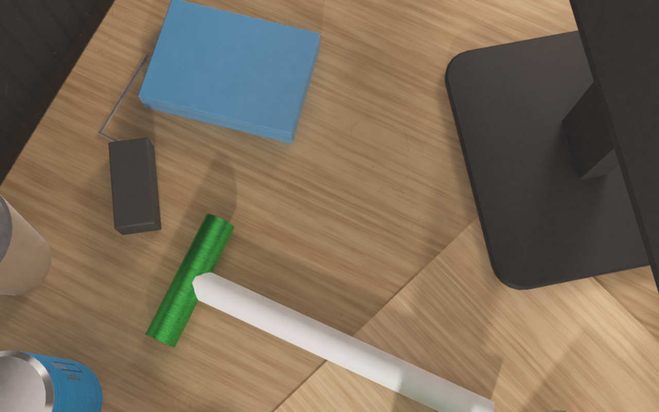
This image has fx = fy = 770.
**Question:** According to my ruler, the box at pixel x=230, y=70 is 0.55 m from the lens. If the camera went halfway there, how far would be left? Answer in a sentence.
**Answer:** It works out to 0.275 m.

